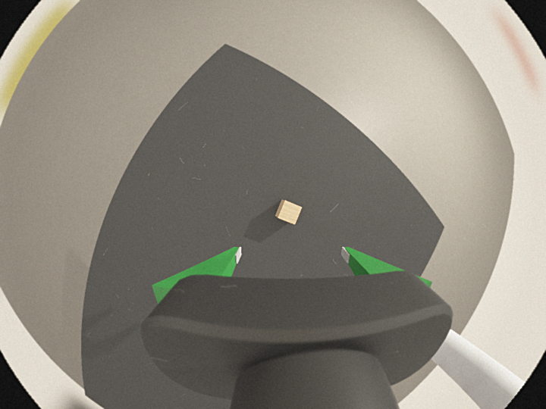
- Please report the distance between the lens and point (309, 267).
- Somewhere near 289 millimetres.
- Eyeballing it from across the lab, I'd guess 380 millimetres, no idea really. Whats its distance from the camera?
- Close to 289 millimetres.
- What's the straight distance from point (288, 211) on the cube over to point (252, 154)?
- Approximately 97 millimetres.
